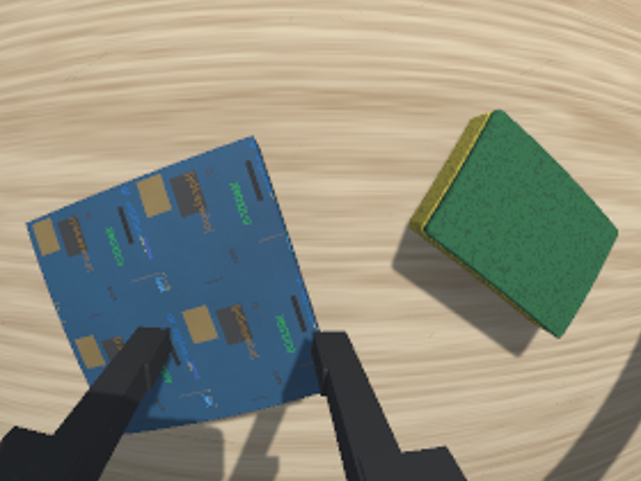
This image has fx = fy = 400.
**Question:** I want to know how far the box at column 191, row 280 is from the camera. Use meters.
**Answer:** About 0.156 m.

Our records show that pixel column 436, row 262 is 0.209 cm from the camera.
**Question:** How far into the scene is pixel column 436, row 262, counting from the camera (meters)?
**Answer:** I think there's been a mix-up: it looks like 0.209 m, not 0.209 cm.

